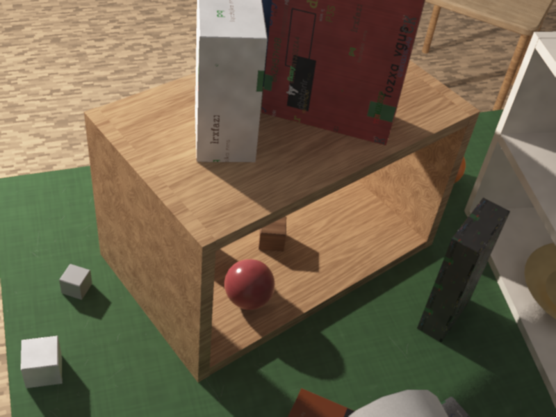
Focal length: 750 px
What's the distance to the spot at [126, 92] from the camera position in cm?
269.7 cm
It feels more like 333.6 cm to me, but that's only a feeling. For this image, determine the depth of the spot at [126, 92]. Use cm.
269.7 cm
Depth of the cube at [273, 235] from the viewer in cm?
105.3 cm
